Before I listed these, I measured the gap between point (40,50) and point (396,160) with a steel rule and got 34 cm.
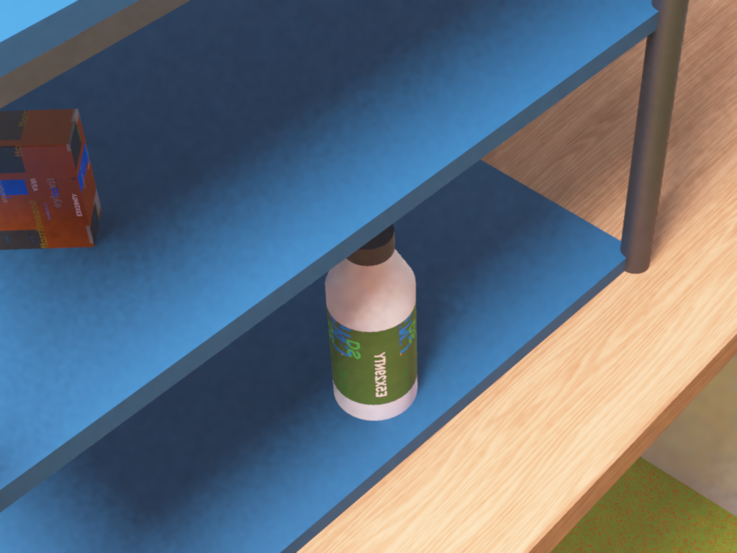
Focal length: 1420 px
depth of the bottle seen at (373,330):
100.8 cm
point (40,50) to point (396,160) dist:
34 cm
